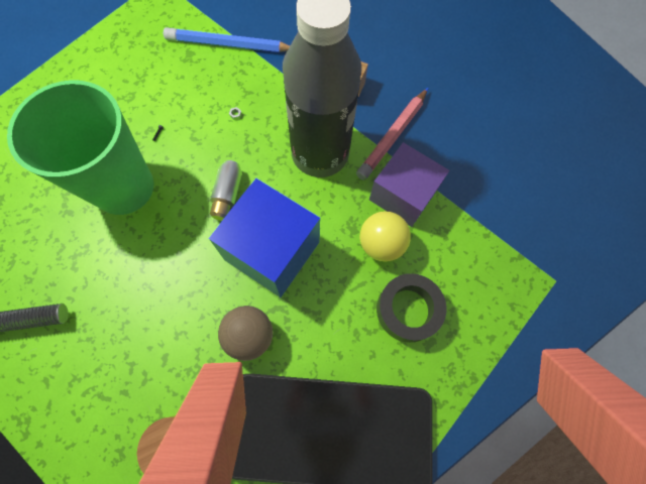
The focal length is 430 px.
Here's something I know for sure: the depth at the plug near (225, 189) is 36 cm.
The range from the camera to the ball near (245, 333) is 30 cm.
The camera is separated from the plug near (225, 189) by 36 cm.
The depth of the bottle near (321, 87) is 27 cm.
